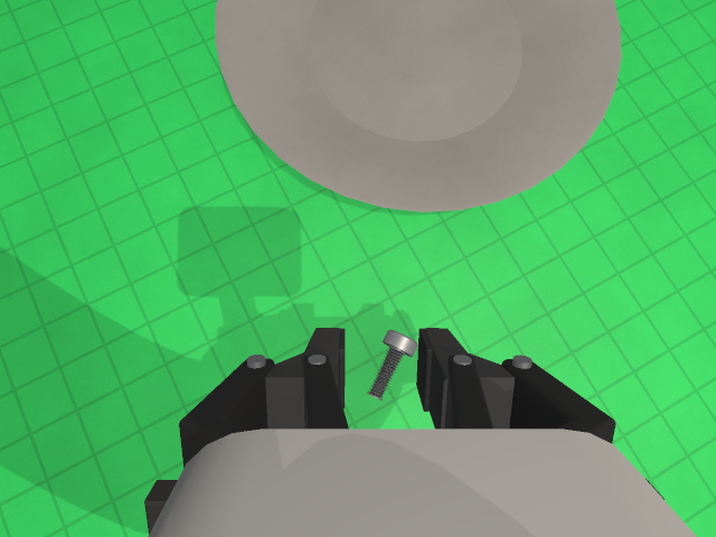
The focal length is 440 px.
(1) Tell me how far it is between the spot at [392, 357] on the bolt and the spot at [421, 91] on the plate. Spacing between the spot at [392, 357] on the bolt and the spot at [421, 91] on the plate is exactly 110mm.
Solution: 110mm.
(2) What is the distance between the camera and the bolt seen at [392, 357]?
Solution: Approx. 156mm.
